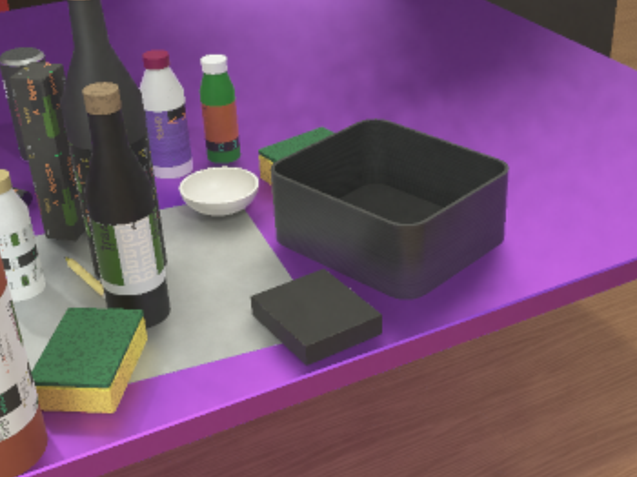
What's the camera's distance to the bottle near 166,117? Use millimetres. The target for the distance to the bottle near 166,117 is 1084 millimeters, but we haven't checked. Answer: 1215 millimeters
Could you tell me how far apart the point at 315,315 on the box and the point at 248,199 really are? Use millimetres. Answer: 245 millimeters
